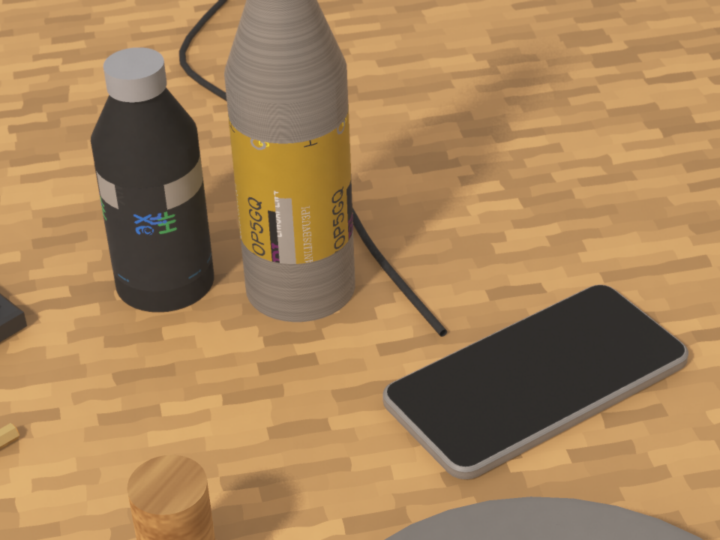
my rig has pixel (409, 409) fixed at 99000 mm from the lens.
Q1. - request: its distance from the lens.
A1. It looks closer to 724 mm, so I'd double-check that 99000 mm.

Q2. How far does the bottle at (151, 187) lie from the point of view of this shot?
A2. 744 mm

